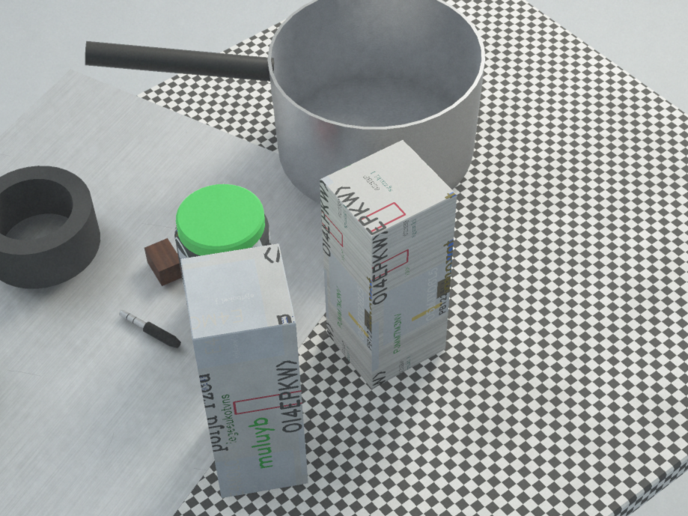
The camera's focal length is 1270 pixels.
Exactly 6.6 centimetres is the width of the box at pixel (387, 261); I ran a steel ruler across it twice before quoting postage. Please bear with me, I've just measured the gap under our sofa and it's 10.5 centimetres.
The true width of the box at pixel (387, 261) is 6.6 centimetres.
